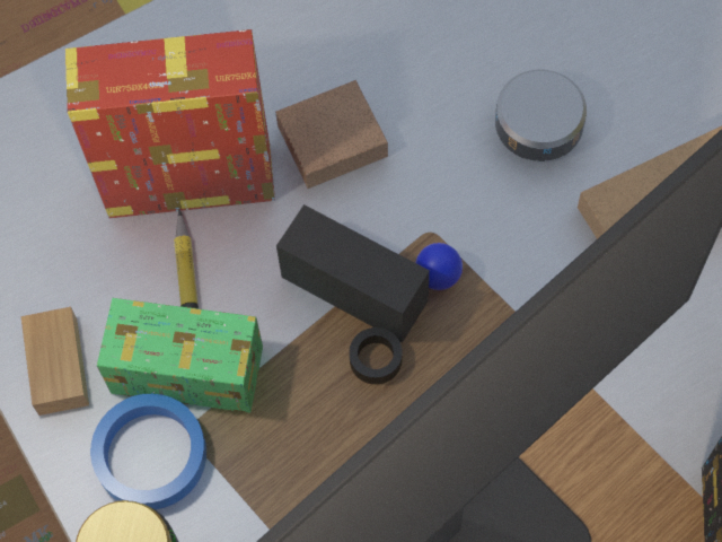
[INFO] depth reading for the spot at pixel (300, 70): 5 ft.
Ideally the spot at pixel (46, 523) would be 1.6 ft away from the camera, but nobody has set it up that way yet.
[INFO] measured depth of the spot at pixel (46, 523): 7.2 ft.
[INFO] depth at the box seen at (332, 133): 4.8 ft.
